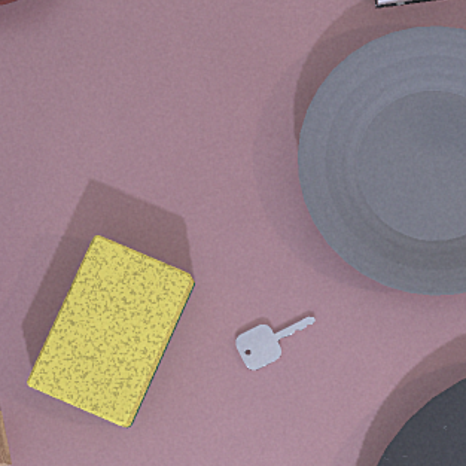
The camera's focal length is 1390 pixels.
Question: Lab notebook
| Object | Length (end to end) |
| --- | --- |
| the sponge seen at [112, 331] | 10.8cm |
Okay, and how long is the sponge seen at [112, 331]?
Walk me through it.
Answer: Real size ~ 10.8 cm, as given
No estimate is needed, so the answer is 10.8 cm.
